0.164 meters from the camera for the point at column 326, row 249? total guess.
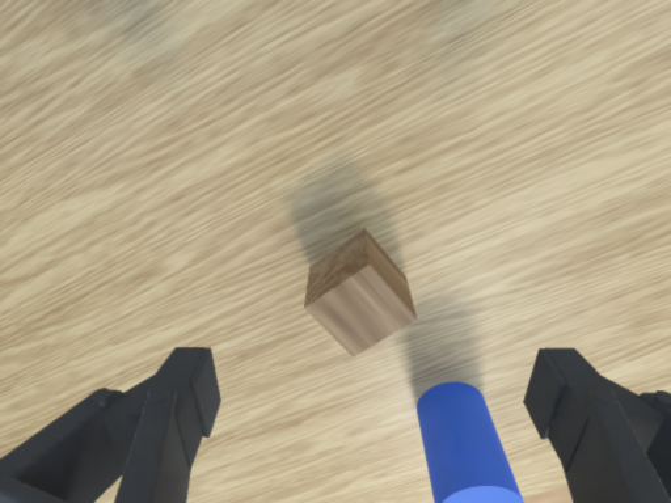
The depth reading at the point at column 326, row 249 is 0.206 meters.
